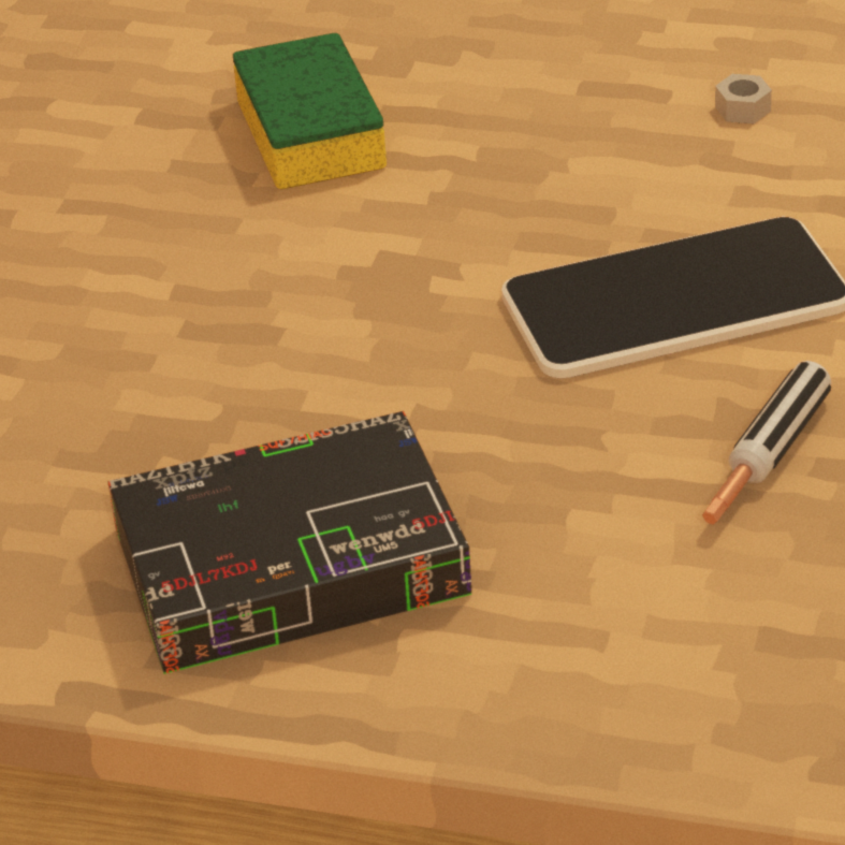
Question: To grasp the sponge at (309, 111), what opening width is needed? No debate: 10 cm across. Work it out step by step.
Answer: Physical size = 10.0 cm (from the question)
No estimate is needed, so the answer is 10.0 cm.
